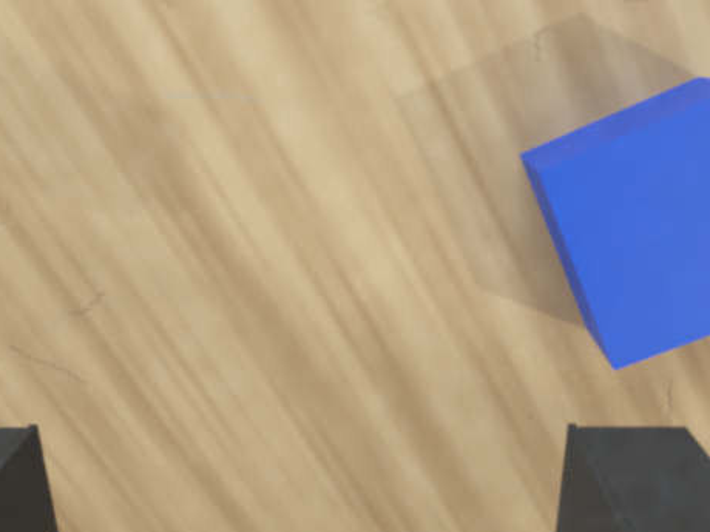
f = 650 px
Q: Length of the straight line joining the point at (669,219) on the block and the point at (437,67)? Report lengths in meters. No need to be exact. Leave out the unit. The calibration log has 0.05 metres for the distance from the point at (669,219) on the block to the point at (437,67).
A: 0.05
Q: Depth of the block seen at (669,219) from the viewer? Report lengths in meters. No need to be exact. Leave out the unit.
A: 0.11
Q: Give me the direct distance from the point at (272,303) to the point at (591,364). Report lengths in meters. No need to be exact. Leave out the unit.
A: 0.07
